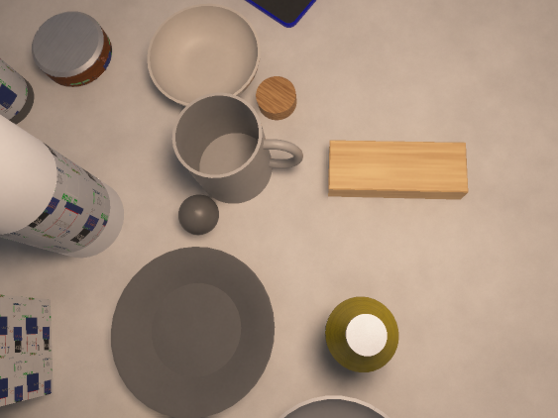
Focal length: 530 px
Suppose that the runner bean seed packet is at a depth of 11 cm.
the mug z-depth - 60.1 cm
